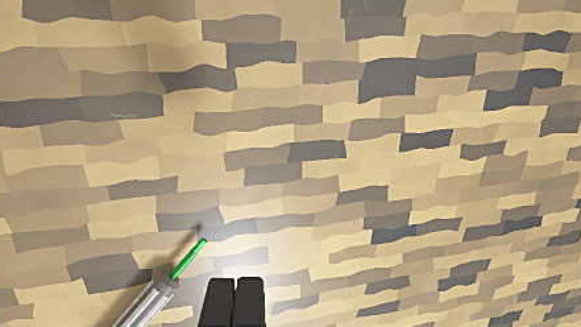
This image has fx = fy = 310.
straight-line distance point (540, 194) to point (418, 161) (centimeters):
13.9
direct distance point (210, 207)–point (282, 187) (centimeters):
5.2
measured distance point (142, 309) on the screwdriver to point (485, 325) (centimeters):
34.2
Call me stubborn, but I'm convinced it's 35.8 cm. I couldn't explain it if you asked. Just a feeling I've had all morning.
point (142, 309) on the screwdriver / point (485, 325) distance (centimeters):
34.2
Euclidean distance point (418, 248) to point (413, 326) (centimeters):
8.9
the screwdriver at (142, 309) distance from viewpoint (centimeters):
19.3
